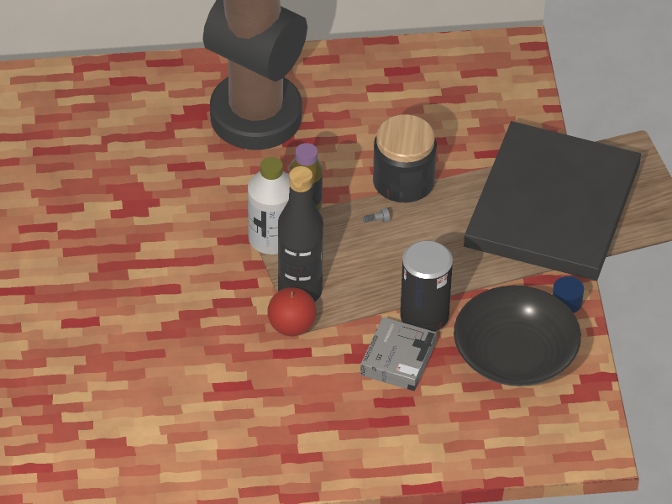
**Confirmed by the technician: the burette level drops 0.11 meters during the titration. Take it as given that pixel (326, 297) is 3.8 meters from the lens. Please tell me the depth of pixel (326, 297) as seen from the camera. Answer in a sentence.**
Pixel (326, 297) has a depth from the camera of 3.8 meters.

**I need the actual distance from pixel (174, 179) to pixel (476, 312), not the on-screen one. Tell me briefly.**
Straight-line distance, pixel (174, 179) to pixel (476, 312): 0.44 meters.

